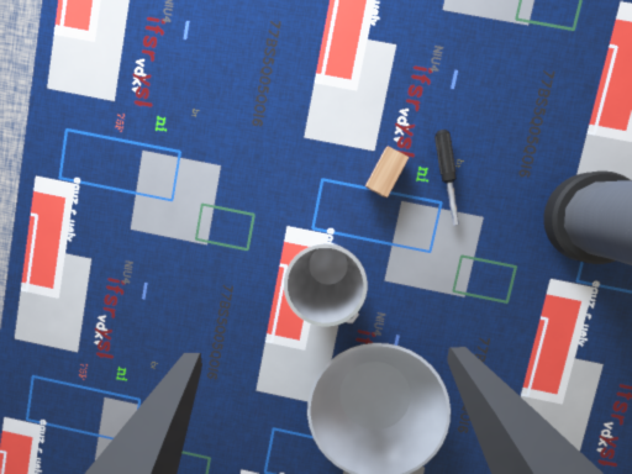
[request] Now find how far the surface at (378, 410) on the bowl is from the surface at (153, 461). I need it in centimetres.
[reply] Around 37.5 centimetres
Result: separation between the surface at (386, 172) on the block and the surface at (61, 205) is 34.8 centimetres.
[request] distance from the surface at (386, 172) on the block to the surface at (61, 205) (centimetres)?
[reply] 34.8 centimetres
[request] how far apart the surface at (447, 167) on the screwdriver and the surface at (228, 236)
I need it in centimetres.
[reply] Around 23.4 centimetres
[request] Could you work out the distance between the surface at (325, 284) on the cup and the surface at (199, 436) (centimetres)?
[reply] Around 22.3 centimetres
